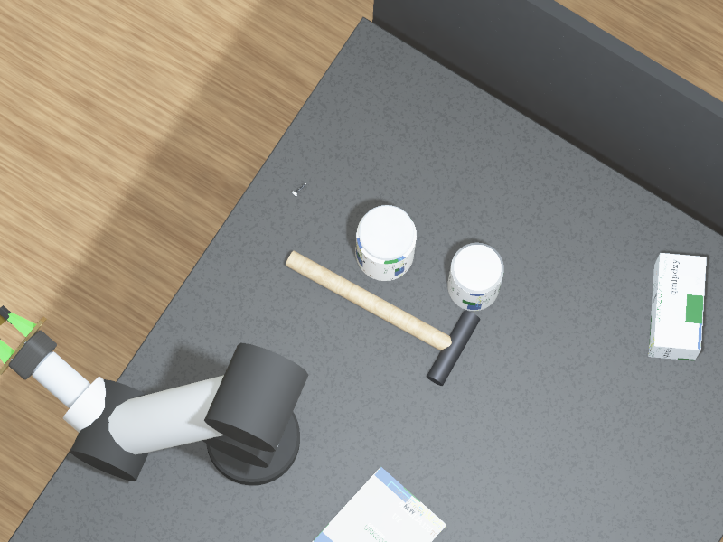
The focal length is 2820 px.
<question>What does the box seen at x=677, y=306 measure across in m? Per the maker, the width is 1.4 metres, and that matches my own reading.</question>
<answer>1.4 metres can't be right. It looks like about 0.07 metres.</answer>
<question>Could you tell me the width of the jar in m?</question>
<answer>about 0.08 metres</answer>
